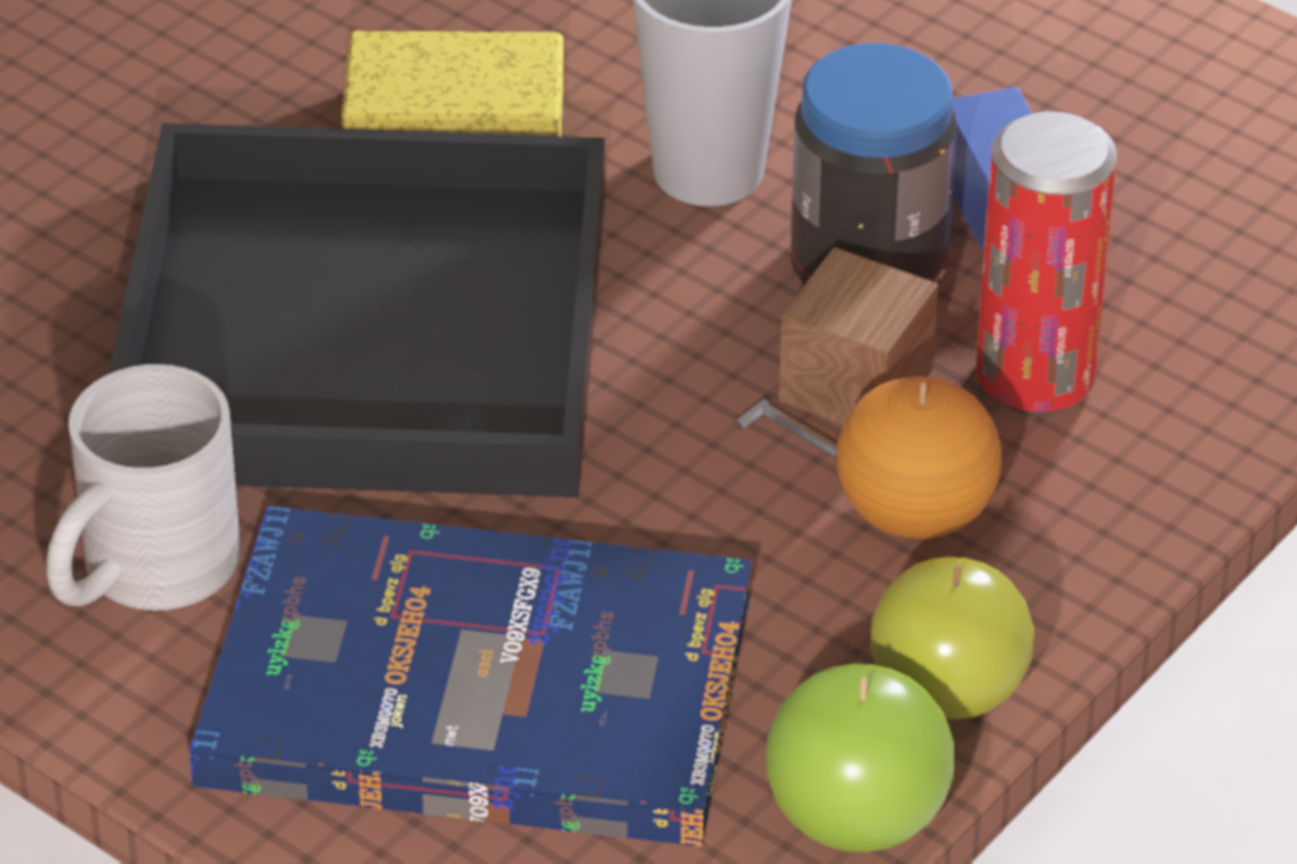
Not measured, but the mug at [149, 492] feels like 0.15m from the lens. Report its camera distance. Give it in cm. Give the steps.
Physical size: about 6.6 cm
Edges: (77, 487), (234, 487)
Apparent size = 234 - 77 = 157 px
Focal length: about 4220 px
Distance from the camera = focal length * physical size / apparent size = 4220 * 6.6 / 157 = 177.4 cm
